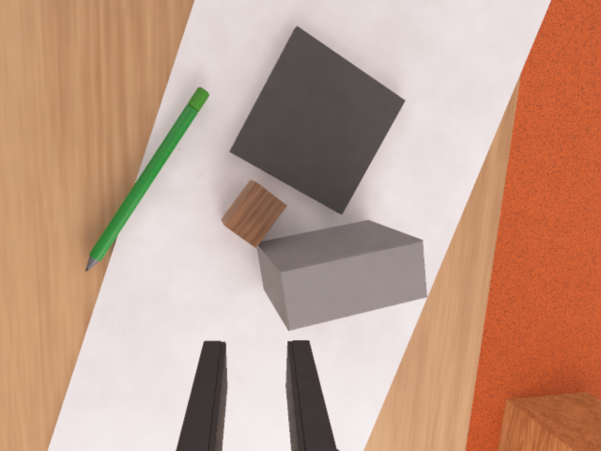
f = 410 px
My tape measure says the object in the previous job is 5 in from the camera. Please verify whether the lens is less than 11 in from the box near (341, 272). yes
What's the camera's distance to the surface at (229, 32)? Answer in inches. 10 in.
